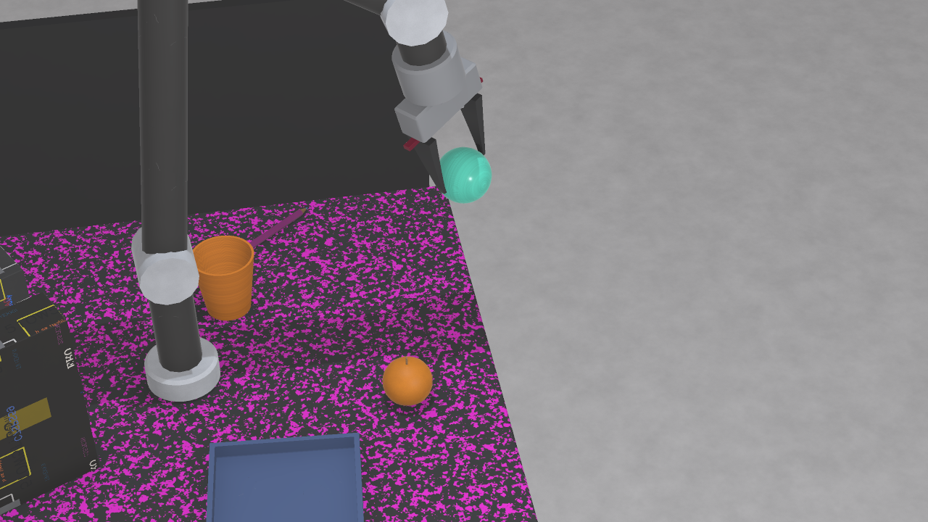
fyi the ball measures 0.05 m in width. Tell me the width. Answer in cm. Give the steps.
Real span ≈ 5.0 cm (from the question)
Answer: 5.0 cm
